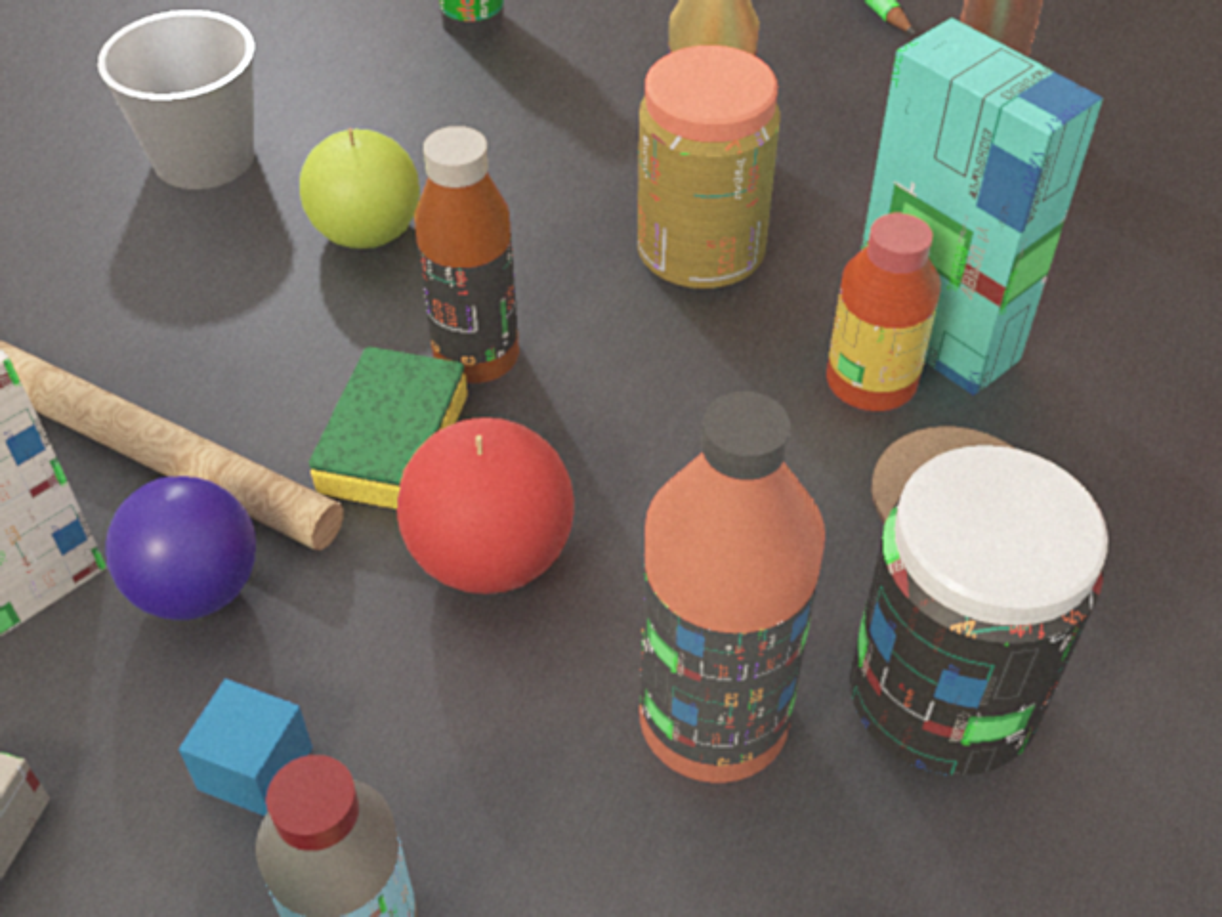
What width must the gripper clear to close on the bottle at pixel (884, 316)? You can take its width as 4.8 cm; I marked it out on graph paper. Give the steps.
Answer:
True size ≈ 4.8 cm (given)
There's nothing to calculate: the width is 4.8 cm.
